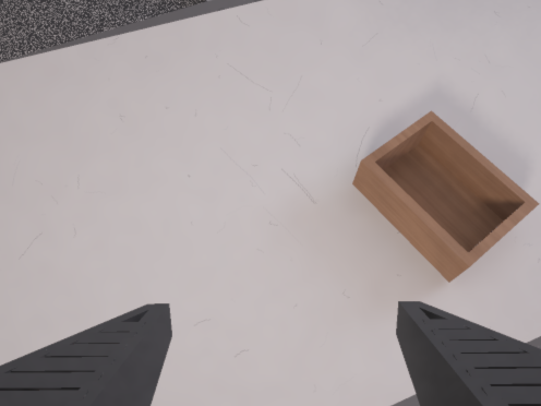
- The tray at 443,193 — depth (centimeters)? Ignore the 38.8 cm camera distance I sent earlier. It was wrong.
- Close to 32.9 cm.
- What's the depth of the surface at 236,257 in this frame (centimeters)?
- About 30.6 cm from the camera.
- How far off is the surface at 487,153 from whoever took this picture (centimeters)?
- 35.1 cm or so.
